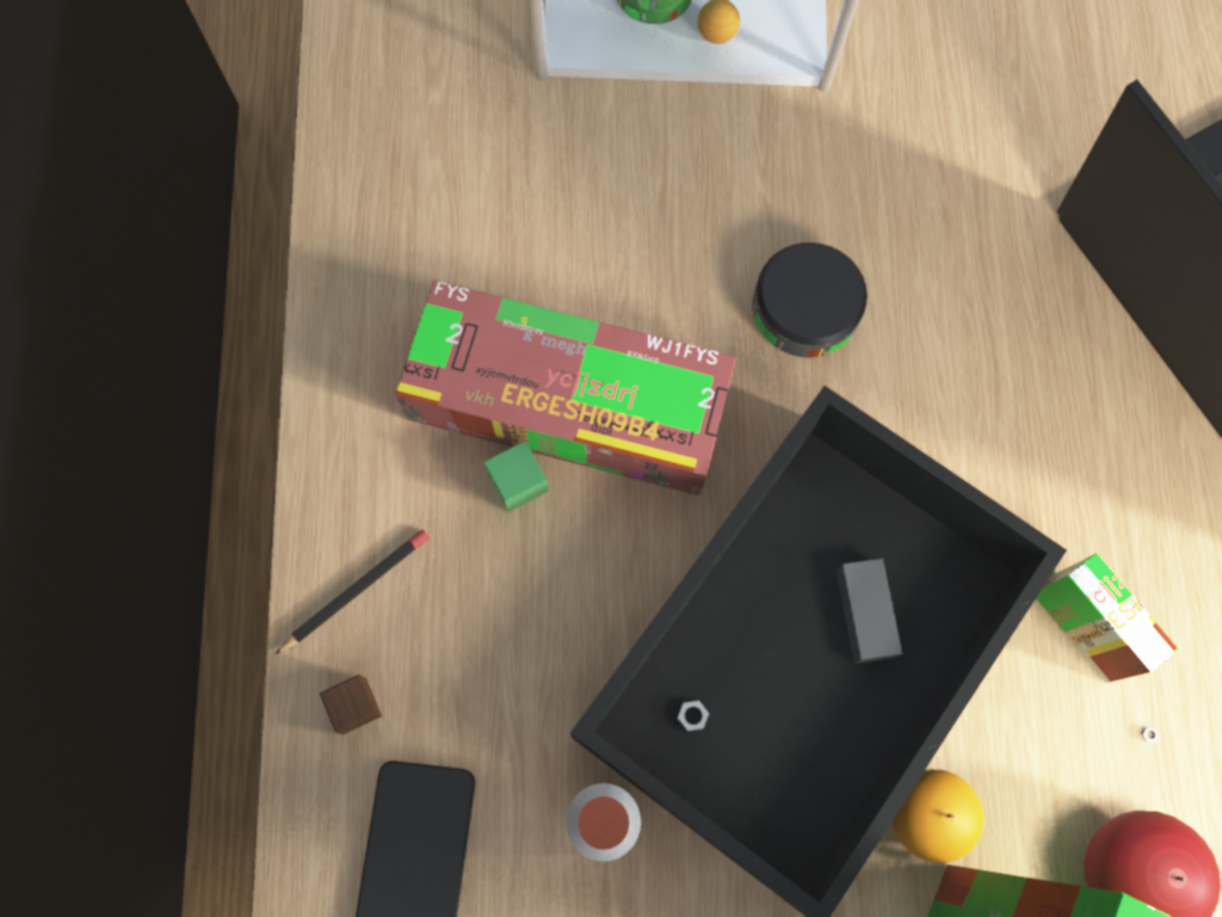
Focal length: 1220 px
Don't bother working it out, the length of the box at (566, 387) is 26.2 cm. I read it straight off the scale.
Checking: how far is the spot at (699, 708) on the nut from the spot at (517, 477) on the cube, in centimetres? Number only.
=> 24.1
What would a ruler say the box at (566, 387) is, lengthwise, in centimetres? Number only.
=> 26.2
